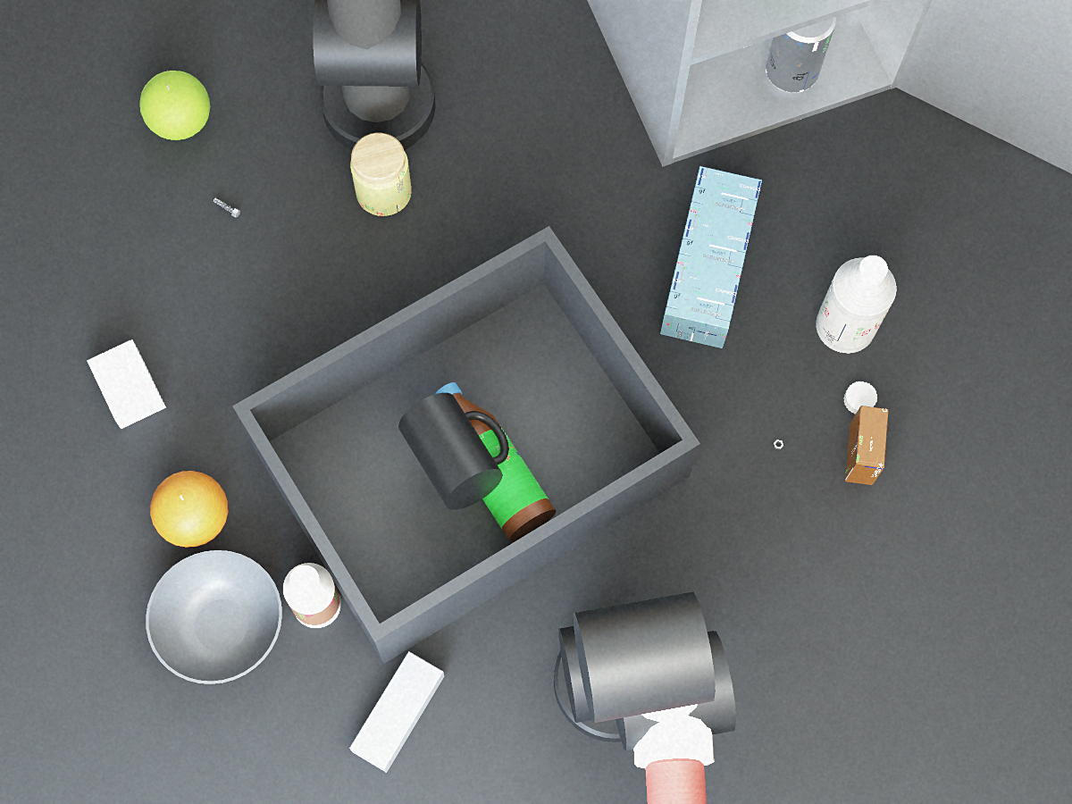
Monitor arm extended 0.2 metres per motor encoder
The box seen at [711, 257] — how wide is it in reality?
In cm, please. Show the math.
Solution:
Depth ≈ 191.9 cm
Endpoints: (680, 250), (743, 264)
Span in the image = √((743 − 680)² + (264 − 250)²) = 65 px
Focal length ≈ 1680 px
Real span = depth × span in the image ÷ focal length = 191.9 × 65 ÷ 1680 = 7.4 cm
